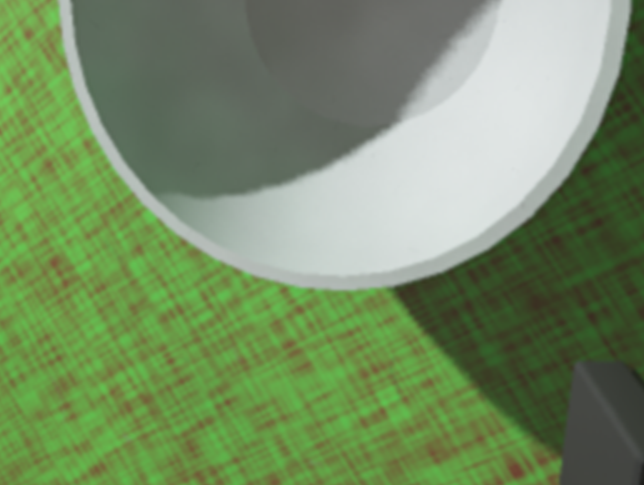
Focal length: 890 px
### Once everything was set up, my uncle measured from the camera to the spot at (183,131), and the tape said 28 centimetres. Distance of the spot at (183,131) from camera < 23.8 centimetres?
no

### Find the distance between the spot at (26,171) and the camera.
34.8 centimetres

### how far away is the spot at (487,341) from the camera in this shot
30.5 centimetres

